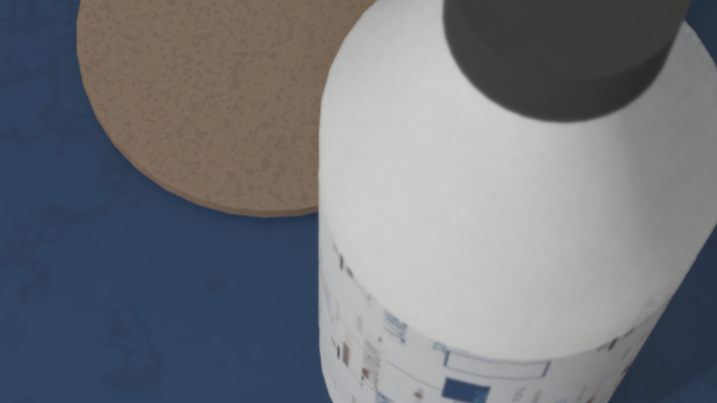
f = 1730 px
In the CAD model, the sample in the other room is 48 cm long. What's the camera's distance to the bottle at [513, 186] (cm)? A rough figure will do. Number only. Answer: 23
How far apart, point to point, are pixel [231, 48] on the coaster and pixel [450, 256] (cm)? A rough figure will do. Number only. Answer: 15
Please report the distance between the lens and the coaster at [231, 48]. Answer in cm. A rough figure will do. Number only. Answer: 38
